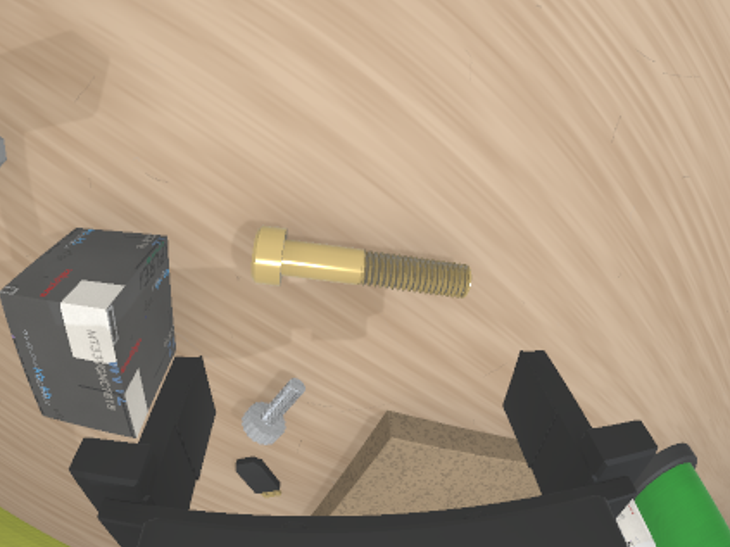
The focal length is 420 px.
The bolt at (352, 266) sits 6.7 inches from the camera.
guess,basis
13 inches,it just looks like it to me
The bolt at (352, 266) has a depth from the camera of 6.7 inches.
